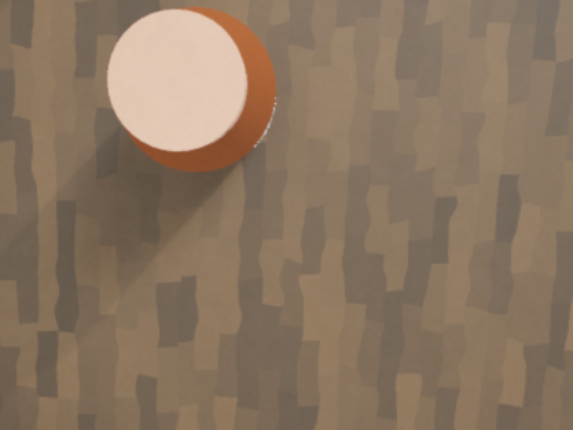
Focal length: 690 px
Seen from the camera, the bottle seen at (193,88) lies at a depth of 15 cm.
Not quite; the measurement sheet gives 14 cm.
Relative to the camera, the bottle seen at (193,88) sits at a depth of 14 cm.
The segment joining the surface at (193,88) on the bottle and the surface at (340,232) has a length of 14 cm.
